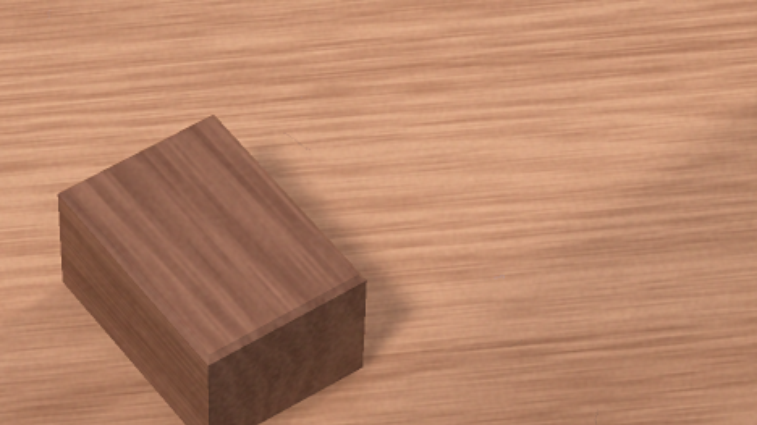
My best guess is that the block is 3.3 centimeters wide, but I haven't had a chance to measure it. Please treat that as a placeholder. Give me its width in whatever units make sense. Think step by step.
Depth ≈ 74.5 cm
Edge pixels: (115, 165), (311, 394)
Size in pixels = √((311 − 115)² + (394 − 165)²) = 301 px
Focal length ≈ 3770 px
Actual size = depth × size in pixels / focal length = 74.5 × 301 / 3770 = 5.9 cm
